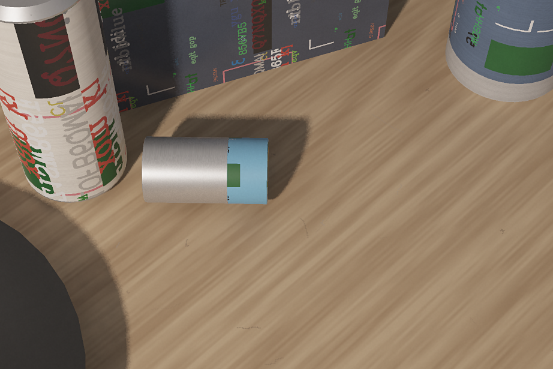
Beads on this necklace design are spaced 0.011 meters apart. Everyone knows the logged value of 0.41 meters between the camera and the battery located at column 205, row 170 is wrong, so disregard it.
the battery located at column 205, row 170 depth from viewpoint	0.47 meters.
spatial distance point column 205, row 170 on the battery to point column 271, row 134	0.06 meters.
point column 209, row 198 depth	0.48 meters.
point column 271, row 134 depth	0.52 meters.
